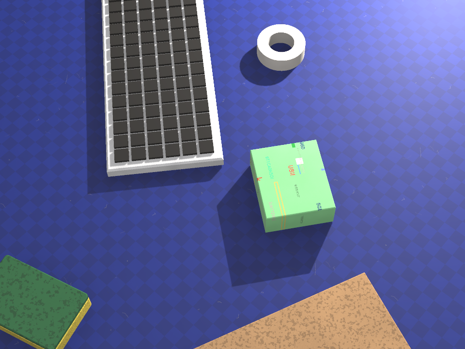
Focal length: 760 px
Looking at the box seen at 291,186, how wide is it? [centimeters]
7.6 cm.
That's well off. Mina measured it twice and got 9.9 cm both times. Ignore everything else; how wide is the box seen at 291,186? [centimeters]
9.9 cm.
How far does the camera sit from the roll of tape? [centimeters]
118.5 cm.
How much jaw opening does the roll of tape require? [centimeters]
7.5 cm.
